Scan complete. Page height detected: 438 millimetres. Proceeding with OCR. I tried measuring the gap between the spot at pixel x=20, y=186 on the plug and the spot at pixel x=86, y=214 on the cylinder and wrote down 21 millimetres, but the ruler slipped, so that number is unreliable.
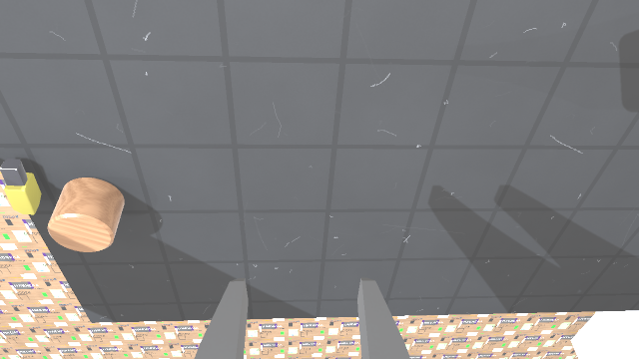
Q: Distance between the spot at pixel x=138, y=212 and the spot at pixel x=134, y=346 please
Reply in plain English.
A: Approximately 2115 millimetres.
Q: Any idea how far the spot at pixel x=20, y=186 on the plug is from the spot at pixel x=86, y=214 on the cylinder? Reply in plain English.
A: I'd say 38 millimetres.
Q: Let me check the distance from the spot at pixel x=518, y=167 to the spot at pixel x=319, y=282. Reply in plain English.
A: My estimate is 152 millimetres.
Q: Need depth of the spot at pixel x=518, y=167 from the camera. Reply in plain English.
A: 267 millimetres from the camera.
